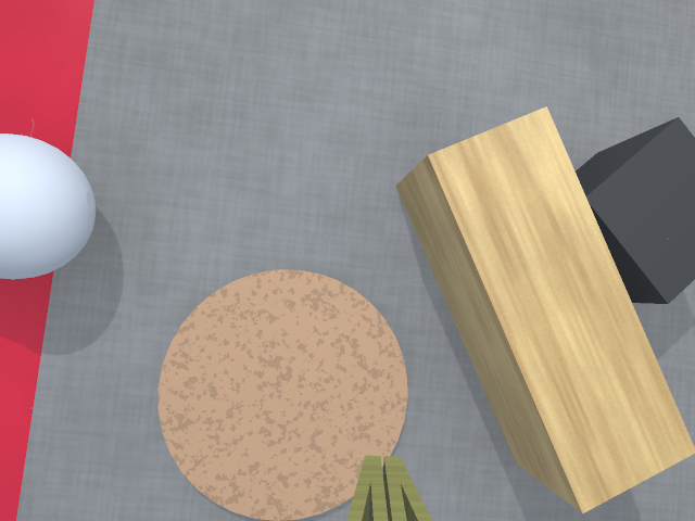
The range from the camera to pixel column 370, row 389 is 20.1 cm.
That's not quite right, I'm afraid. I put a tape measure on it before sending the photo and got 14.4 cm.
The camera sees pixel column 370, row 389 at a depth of 14.4 cm.
